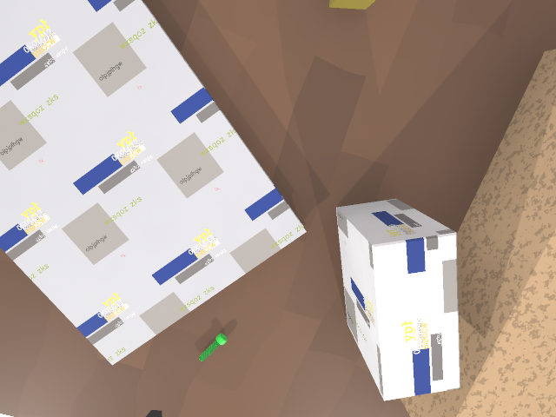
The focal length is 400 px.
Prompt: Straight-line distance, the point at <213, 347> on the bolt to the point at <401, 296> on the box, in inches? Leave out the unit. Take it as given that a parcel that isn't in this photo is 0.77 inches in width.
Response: 5

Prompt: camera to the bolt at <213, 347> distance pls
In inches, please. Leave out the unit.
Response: 10

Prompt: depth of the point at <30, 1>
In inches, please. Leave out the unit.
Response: 7

